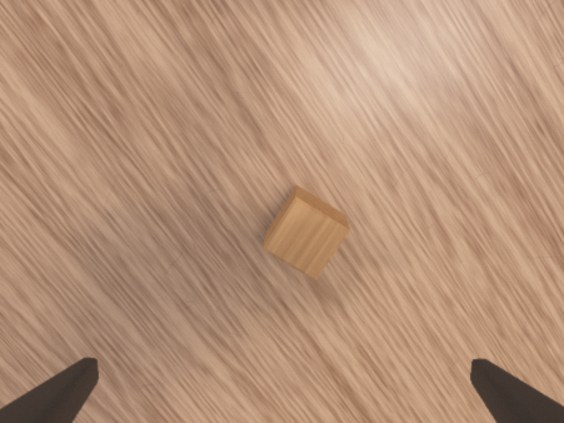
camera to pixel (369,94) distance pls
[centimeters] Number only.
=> 21.3
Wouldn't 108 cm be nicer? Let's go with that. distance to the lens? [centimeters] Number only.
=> 21.3
